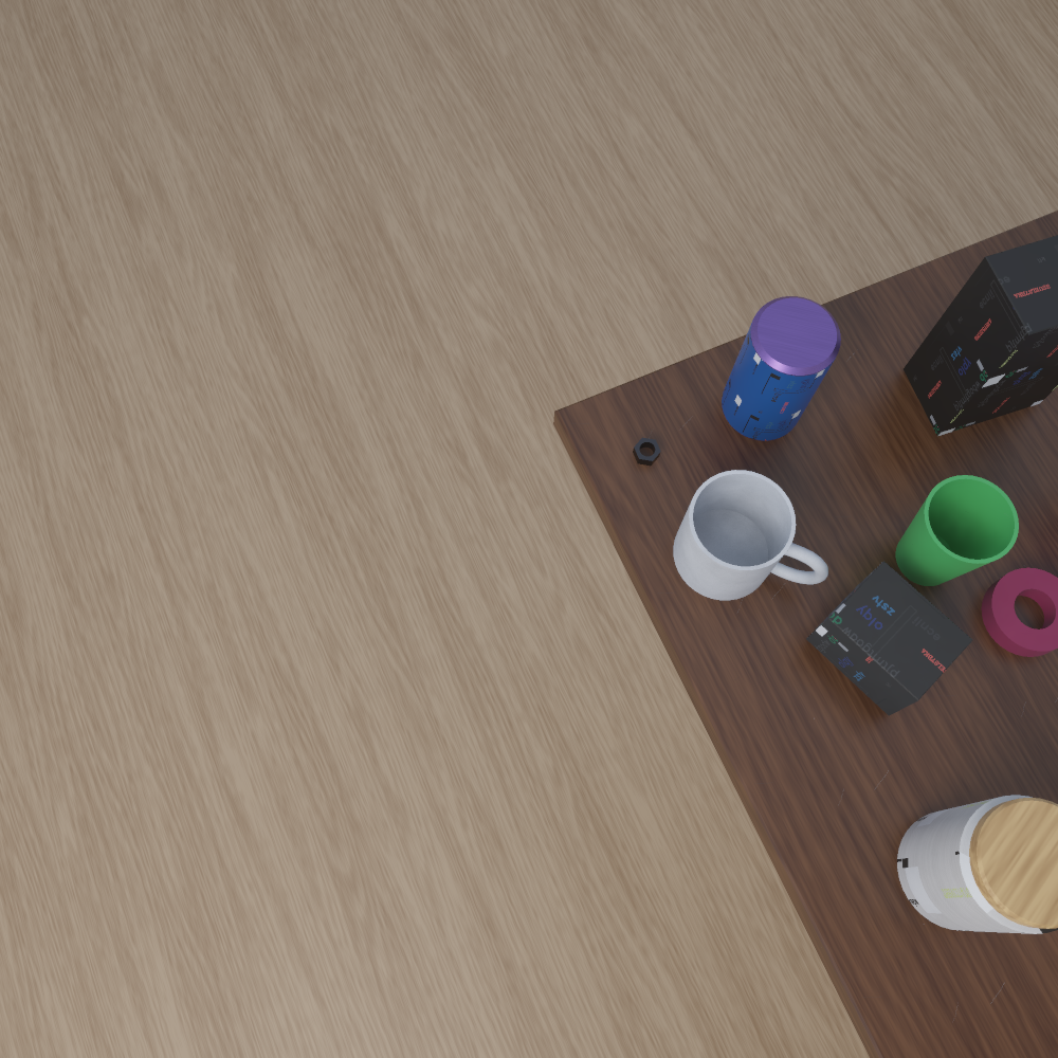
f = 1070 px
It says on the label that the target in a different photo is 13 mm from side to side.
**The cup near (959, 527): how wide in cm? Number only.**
9.1

